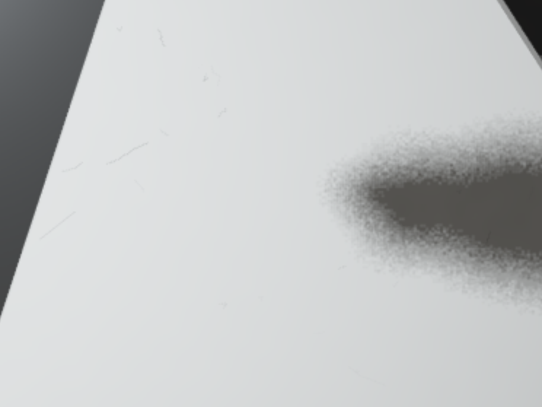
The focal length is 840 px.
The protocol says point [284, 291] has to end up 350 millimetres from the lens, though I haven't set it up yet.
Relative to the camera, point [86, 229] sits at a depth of 325 millimetres.
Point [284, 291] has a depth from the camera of 342 millimetres.
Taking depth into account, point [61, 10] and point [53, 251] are 94 millimetres apart.
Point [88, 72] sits 300 millimetres from the camera.
